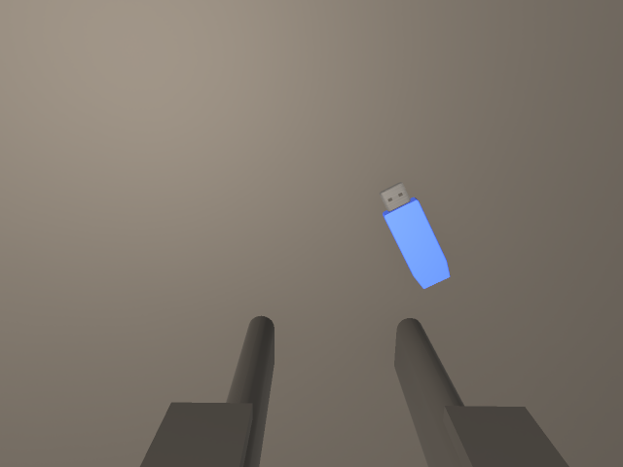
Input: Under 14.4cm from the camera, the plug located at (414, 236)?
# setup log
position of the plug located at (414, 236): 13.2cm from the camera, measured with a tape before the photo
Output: yes
